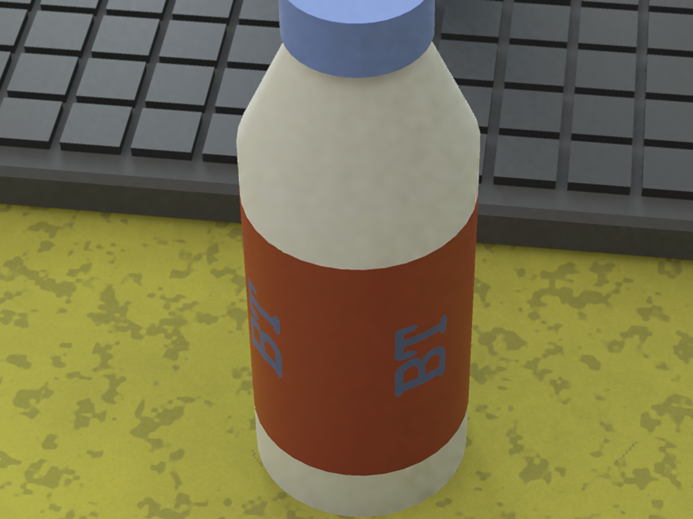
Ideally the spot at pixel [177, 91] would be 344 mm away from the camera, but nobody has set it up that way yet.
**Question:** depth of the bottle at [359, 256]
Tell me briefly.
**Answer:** Looks like 396 mm.

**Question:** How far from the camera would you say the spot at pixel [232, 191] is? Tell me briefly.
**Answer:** 515 mm from the camera.

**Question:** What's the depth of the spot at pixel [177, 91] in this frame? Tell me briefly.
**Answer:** Approximately 537 mm.

